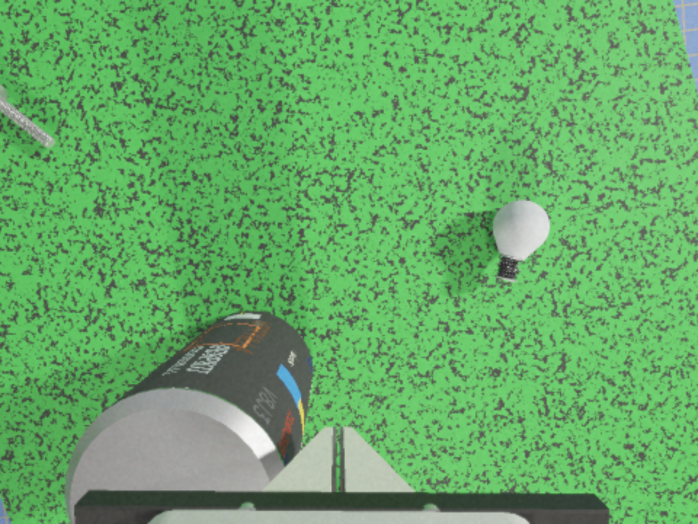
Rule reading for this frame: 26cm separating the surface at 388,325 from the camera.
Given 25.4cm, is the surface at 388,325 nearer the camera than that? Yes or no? No
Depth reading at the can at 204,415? 13cm
